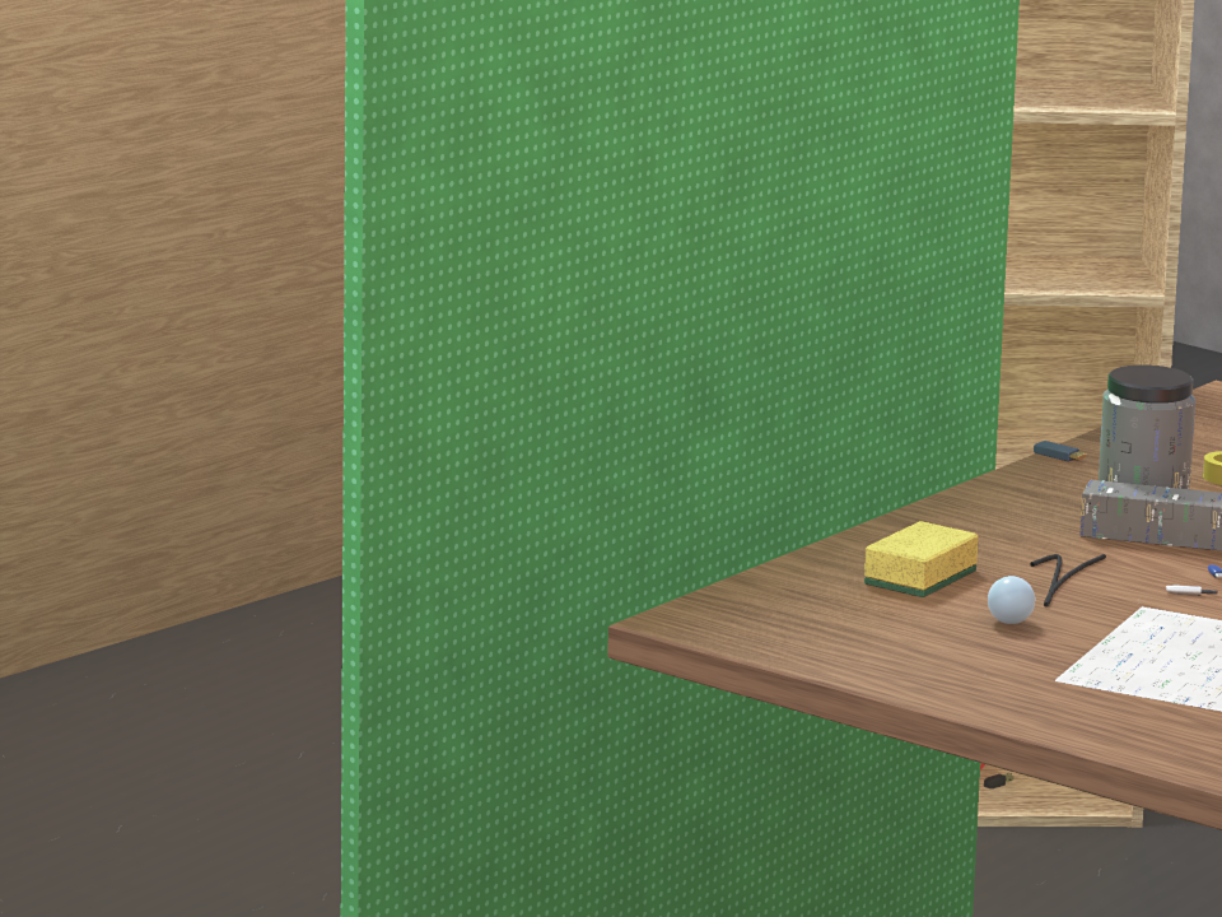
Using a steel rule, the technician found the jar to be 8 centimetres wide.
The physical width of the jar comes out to 8 centimetres.
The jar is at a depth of 379 centimetres.
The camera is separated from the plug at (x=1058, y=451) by 400 centimetres.
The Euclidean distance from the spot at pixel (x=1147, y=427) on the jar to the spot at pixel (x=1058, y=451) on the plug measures 22 centimetres.
